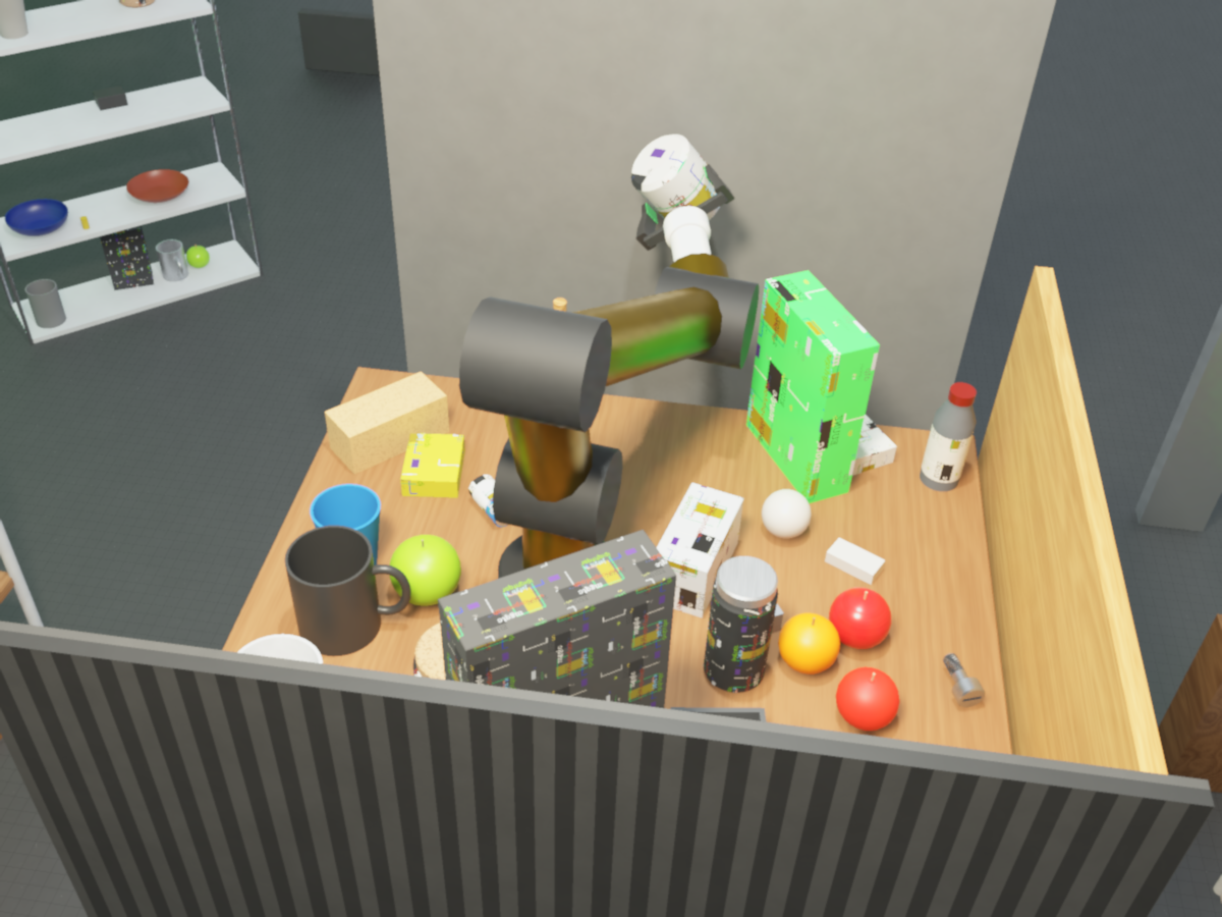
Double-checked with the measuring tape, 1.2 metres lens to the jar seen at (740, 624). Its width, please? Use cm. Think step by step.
Depth = 120.0 cm (as stated)
Opposite edges: (709, 619), (772, 629)
Apparent size = √((772 - 709)² + (629 - 619)²) = 64 px
Focal length ≈ 1260 px
Real size = depth · apparent size / focal length = 120.0 · 64 / 1260 = 6.1 cm
